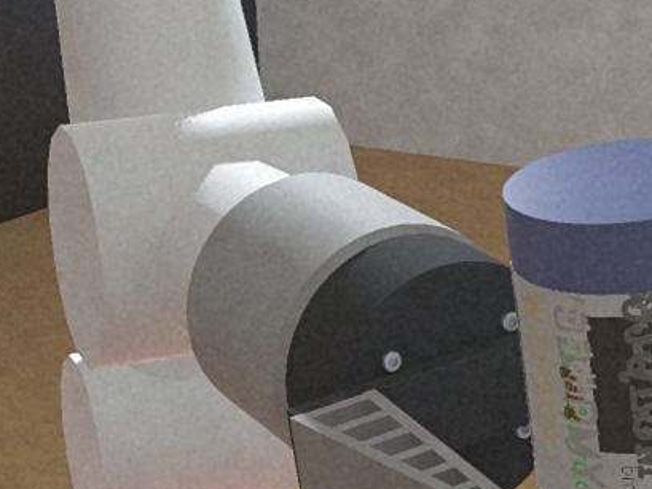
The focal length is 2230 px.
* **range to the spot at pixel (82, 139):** 66.8 cm
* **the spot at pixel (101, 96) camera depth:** 71.8 cm
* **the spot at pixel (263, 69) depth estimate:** 509.1 cm
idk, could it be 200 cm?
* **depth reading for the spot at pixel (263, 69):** 509.1 cm
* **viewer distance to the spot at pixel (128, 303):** 65.7 cm
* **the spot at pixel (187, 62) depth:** 71 cm
